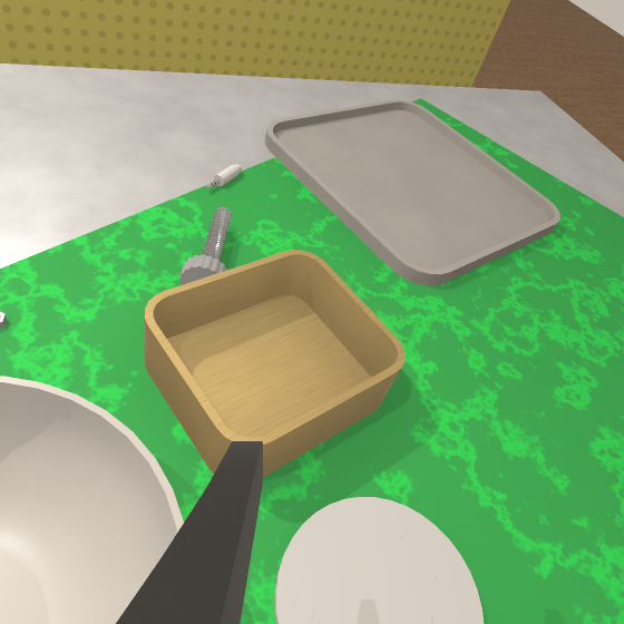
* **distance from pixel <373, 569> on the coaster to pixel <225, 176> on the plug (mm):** 302
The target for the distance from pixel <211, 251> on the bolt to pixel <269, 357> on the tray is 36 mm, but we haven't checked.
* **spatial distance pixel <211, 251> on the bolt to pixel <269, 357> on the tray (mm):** 81
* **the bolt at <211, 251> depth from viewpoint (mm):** 351
